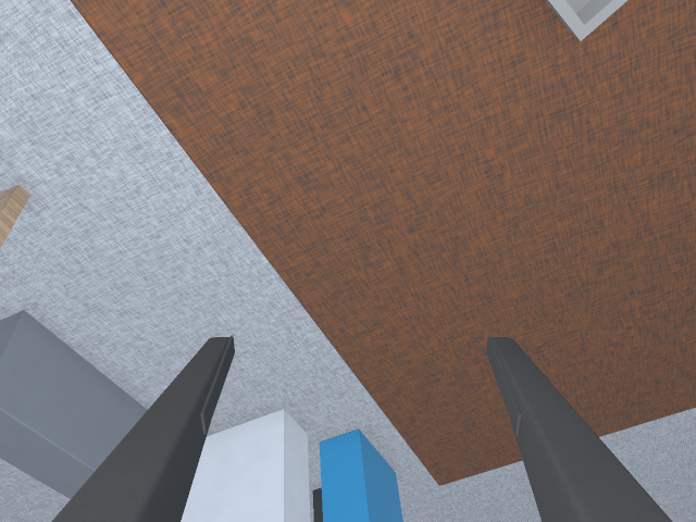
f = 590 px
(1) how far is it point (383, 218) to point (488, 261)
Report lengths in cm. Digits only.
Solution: 11.9
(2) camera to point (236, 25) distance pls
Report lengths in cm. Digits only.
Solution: 40.3
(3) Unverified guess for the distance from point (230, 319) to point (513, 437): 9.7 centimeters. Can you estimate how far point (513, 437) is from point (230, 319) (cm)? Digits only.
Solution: 96.2
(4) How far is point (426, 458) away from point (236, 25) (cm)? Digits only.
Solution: 59.8
